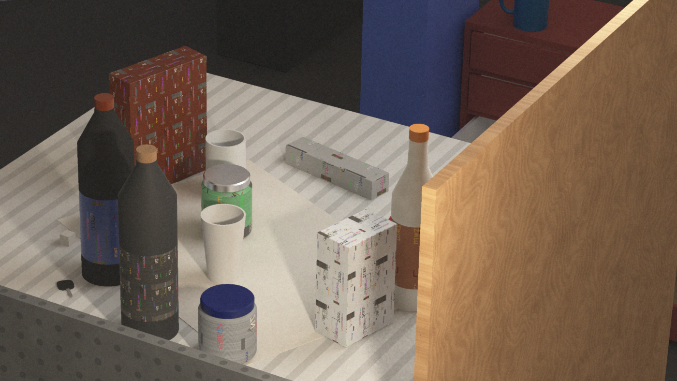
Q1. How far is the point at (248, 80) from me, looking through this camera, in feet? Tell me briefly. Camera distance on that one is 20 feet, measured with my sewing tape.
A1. According to the information above, 20 feet.

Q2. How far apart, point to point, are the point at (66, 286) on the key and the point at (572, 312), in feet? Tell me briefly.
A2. Straight line: 2.6 feet.

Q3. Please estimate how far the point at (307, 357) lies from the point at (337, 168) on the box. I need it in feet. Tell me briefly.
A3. 1.8 feet

